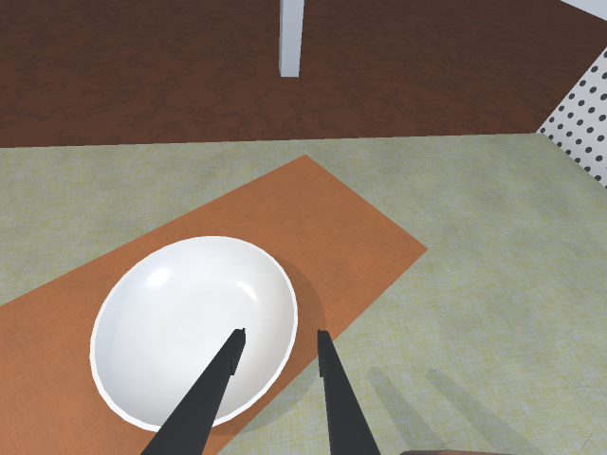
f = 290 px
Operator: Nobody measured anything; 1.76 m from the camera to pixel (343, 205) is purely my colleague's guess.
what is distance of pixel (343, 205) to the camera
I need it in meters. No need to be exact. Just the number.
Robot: 0.35
